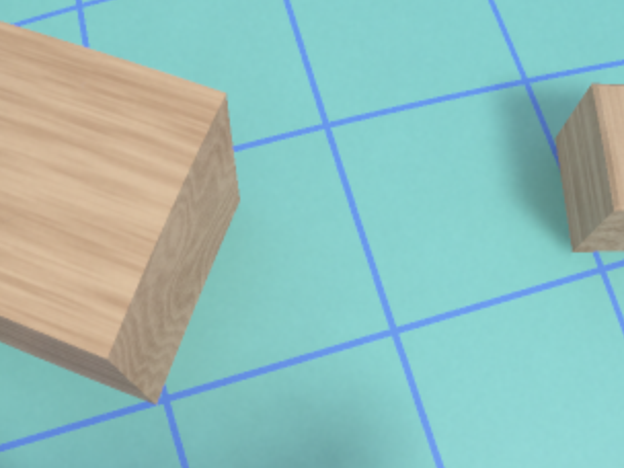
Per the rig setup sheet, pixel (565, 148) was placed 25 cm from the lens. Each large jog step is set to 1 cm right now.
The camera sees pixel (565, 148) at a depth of 25 cm.
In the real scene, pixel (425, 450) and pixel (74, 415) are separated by 9.9 cm, point to point.
